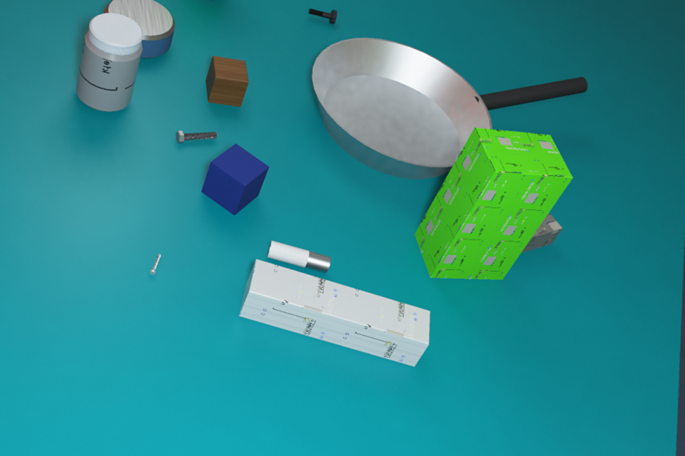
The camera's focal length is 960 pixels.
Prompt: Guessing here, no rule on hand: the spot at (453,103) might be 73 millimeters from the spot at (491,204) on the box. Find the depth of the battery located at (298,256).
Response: The battery located at (298,256) is at a depth of 998 millimeters.

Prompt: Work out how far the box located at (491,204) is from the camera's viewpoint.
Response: The box located at (491,204) sits 987 millimeters from the camera.

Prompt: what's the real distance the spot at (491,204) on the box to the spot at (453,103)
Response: Between the spot at (491,204) on the box and the spot at (453,103), the distance is 321 millimeters.

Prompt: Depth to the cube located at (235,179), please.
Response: Along the camera's viewing axis, the cube located at (235,179) is 1001 millimeters out.

